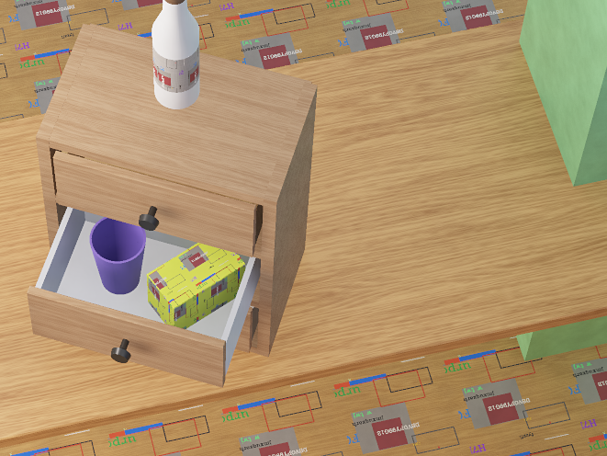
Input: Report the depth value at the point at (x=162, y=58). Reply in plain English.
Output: Along the camera's viewing axis, the point at (x=162, y=58) is 9.2 ft out.
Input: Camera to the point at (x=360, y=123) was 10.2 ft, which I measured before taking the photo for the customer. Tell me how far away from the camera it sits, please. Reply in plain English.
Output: The point at (x=360, y=123) sits 10.2 ft from the camera.
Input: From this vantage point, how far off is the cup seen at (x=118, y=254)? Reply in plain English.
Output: The depth at the cup seen at (x=118, y=254) is 9.2 ft.
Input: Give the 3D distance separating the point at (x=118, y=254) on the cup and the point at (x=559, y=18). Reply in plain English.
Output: As the crow flies, the point at (x=118, y=254) on the cup to the point at (x=559, y=18) is 2.2 ft.
